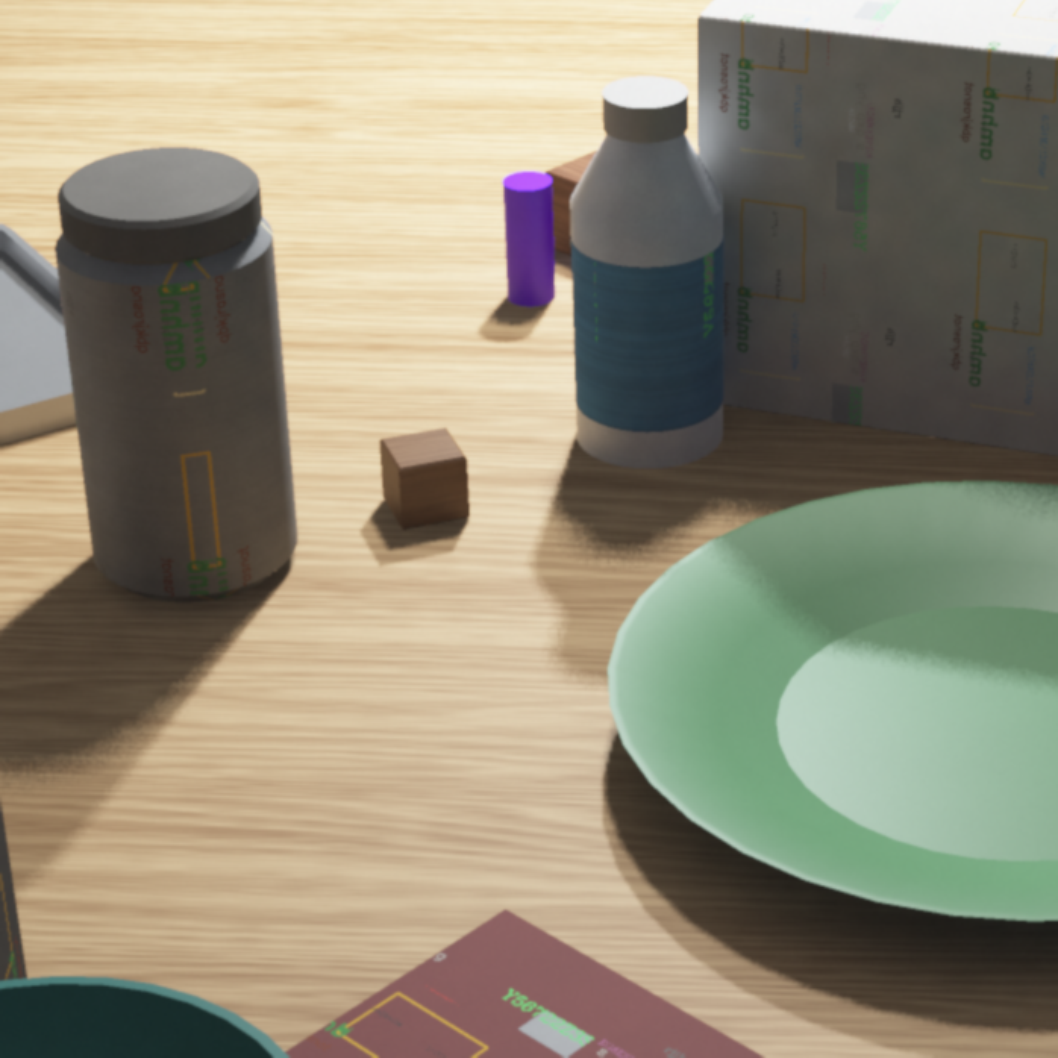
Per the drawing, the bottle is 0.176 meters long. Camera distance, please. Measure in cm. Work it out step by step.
True size ≈ 17.6 cm (as stated)
Endpoints: (646, 76), (646, 467)
Apparent size = 467 − 76 = 391 px
Focal length ≈ 2900 px
Distance from the camera = focal length × true size ÷ apparent size = 2900 × 17.6 ÷ 391 = 130.5 cm
